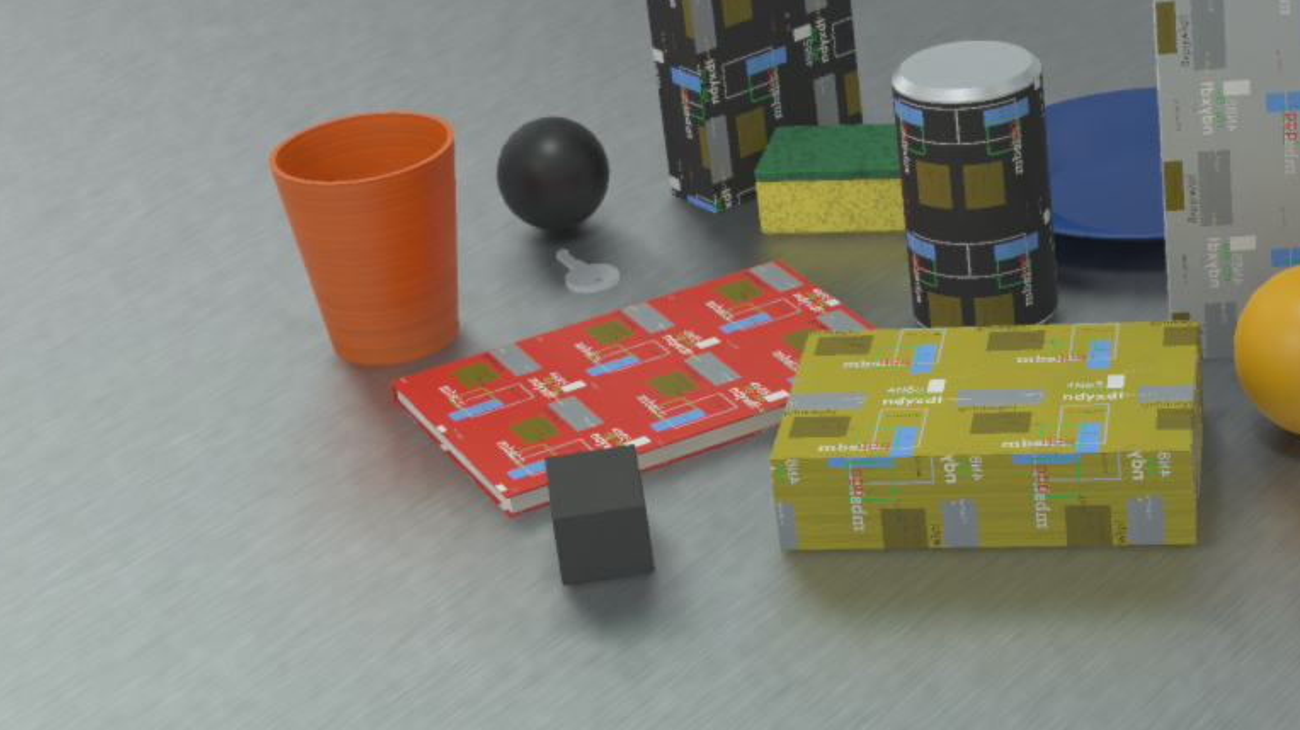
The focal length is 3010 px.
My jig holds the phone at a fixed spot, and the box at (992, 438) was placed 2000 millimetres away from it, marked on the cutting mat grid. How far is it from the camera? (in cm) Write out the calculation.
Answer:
Distance = 200.0 cm (given)
There's nothing to calculate: the depth is 200.0 cm.
